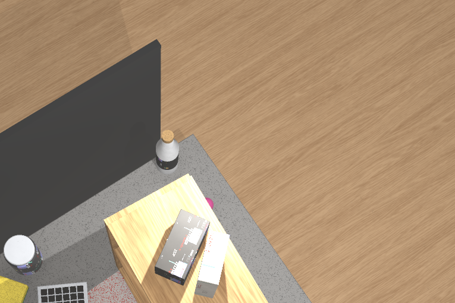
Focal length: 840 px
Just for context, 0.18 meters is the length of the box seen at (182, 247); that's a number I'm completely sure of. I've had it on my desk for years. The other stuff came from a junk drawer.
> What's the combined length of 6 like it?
Going by the figure you gave, it's 1.08 meters.
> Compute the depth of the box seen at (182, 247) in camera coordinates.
The camera is 2.17 meters from the box seen at (182, 247).
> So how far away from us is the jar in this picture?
Depth: 2.78 meters.
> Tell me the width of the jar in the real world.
0.11 meters
